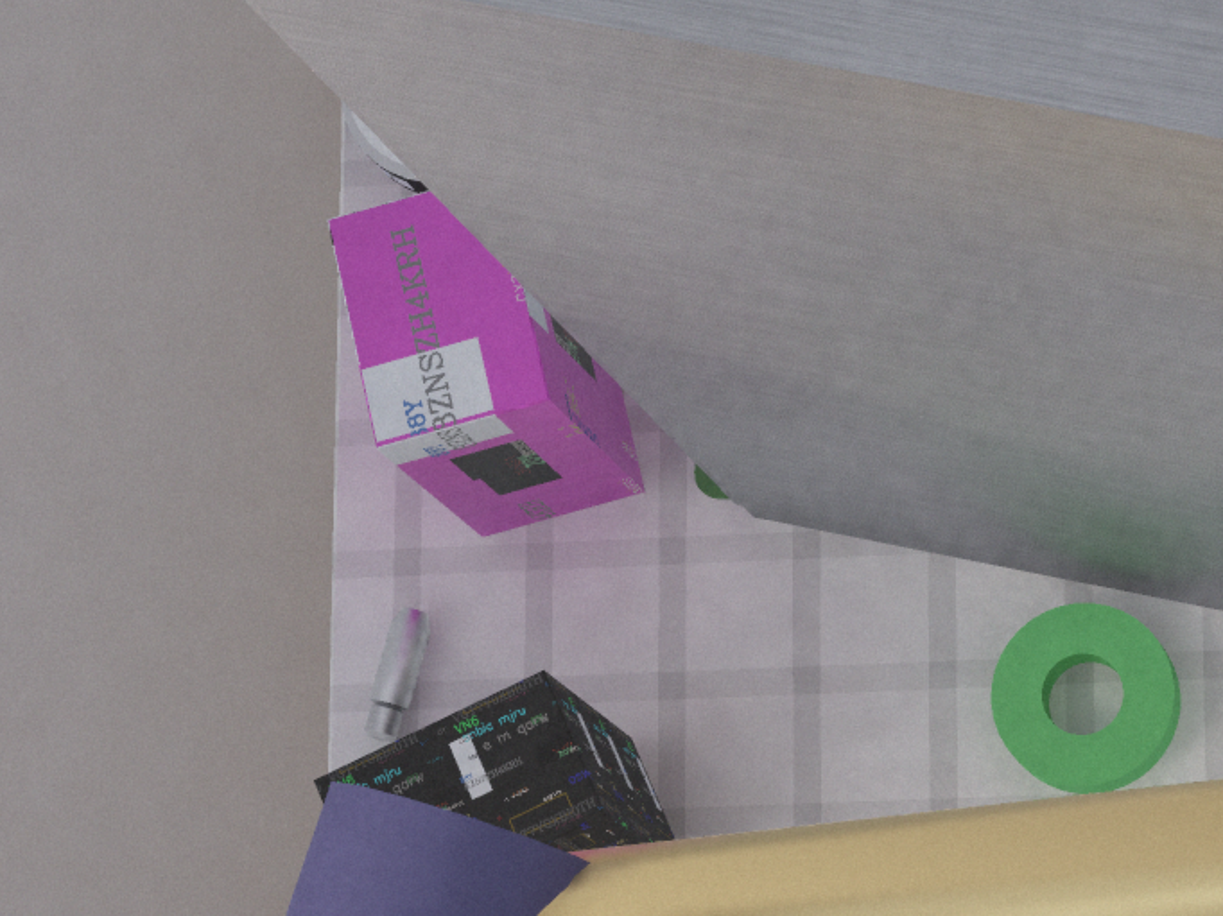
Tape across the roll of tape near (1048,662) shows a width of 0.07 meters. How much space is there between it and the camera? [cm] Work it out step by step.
Physical span ≈ 7.0 cm (given)
Opposite edges: (1018, 630), (1152, 765)
Span in pixels = √((1152 - 1018)² + (765 - 630)²) = 190 px
Focal length ≈ 5910 px
Distance = focal length × physical span / span in pixels = 5910 × 7.0 / 190 = 217.7 cm
